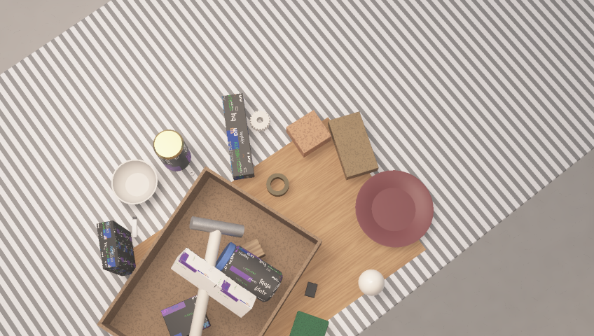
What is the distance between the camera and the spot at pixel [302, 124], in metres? about 1.67 m
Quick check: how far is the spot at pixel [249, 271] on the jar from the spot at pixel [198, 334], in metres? about 0.17 m
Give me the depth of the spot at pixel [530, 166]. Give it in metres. about 1.69 m
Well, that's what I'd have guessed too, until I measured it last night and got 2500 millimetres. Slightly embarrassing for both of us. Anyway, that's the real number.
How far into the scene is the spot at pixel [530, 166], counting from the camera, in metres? 2.5 m
